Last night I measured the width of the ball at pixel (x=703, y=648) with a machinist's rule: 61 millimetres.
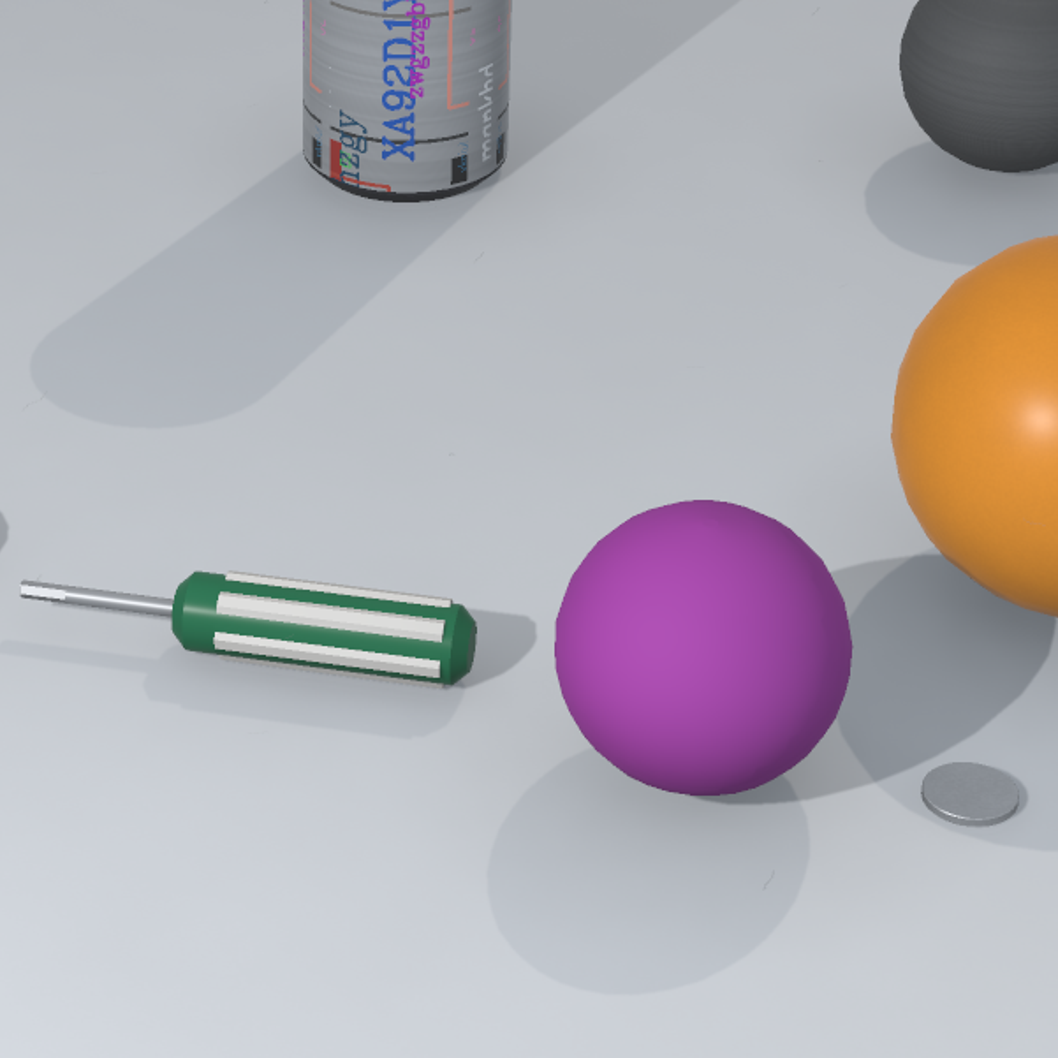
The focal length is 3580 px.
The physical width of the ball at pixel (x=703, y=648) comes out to 61 millimetres.
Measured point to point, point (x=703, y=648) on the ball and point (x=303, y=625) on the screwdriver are 106 millimetres apart.
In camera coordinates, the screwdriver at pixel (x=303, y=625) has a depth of 800 millimetres.
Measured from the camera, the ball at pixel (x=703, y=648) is 730 millimetres away.
